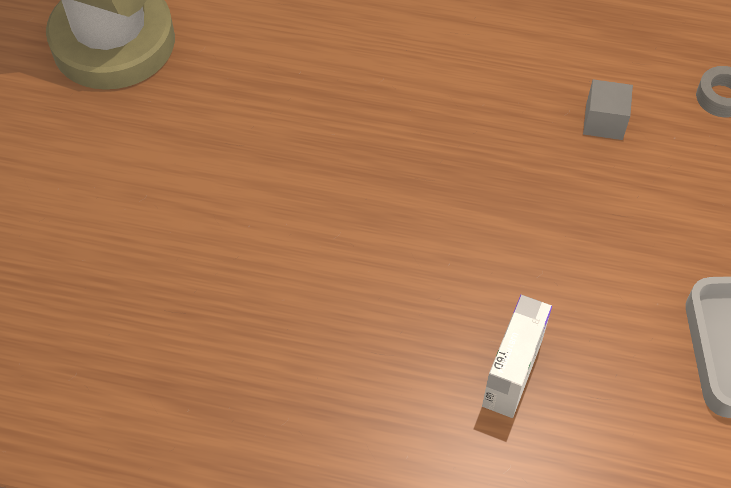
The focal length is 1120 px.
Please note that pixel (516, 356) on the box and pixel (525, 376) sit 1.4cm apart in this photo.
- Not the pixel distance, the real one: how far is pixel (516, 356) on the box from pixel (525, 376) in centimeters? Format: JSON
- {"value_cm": 1.4}
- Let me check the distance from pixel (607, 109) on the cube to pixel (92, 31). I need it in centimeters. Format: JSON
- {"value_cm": 39.3}
